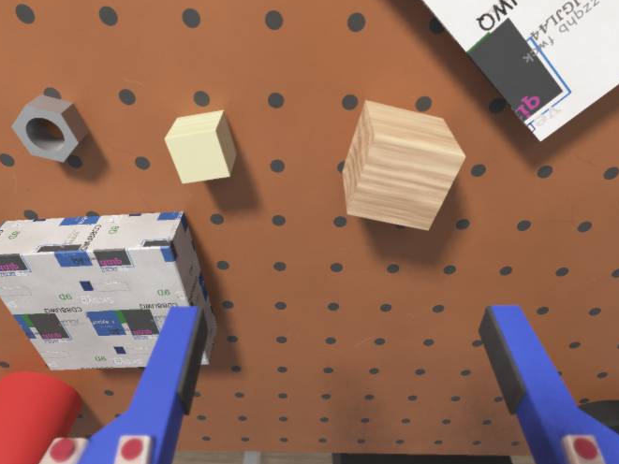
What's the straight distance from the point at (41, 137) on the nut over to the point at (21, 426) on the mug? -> Approx. 22 cm
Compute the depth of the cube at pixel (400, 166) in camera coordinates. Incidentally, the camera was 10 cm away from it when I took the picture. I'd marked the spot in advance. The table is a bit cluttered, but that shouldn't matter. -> 10 cm
